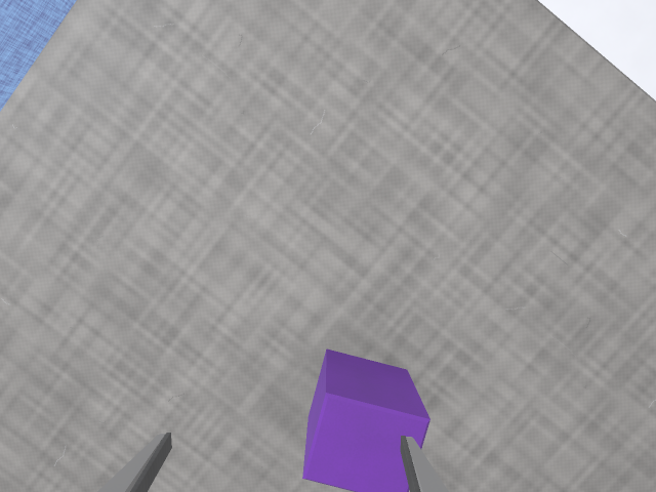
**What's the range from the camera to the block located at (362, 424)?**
17 cm

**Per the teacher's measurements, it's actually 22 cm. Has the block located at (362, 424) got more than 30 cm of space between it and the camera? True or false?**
false

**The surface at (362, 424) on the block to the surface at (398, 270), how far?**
10 cm

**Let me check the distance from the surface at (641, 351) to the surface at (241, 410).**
26 cm

